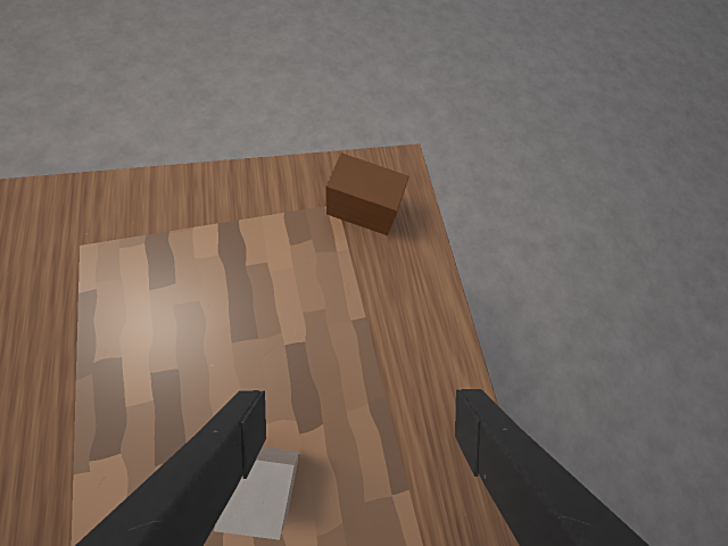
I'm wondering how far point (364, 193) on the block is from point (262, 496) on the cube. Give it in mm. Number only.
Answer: 266
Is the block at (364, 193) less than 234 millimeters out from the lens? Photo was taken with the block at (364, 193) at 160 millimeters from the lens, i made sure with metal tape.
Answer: yes
